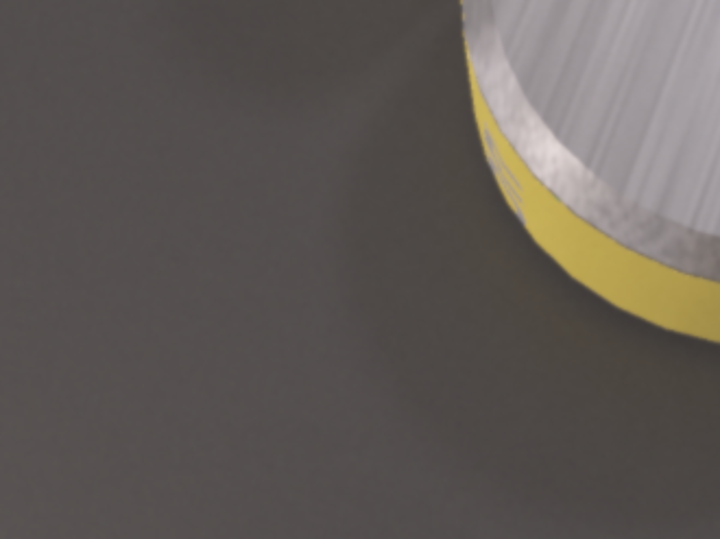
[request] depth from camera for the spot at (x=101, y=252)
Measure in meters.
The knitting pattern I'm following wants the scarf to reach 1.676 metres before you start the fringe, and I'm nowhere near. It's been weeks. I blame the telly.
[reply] 0.197 meters
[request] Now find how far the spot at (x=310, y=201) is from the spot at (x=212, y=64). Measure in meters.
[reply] 0.029 meters
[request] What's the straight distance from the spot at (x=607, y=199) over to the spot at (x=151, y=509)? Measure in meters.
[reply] 0.079 meters
